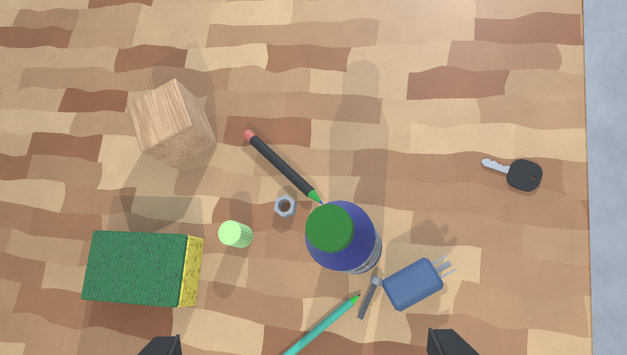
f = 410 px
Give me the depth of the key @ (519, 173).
It's 367 mm away.
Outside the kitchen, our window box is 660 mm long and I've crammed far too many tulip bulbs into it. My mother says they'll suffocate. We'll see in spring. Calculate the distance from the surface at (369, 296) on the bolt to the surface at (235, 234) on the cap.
Just about 133 mm.
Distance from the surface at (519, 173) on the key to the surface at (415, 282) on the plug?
The distance is about 139 mm.
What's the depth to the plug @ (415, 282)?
330 mm, roughly.
